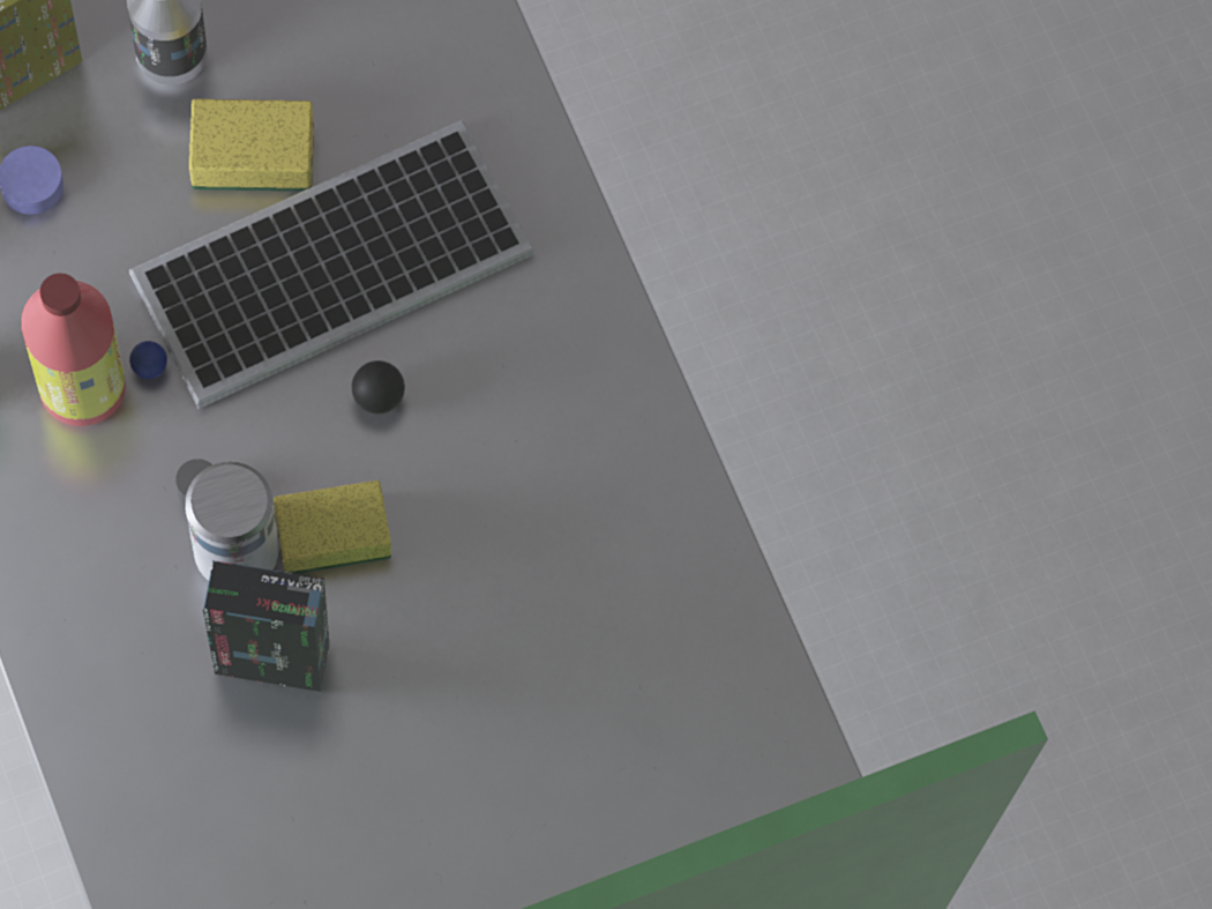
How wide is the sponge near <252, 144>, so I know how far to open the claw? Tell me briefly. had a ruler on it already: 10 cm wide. 10 cm wide.
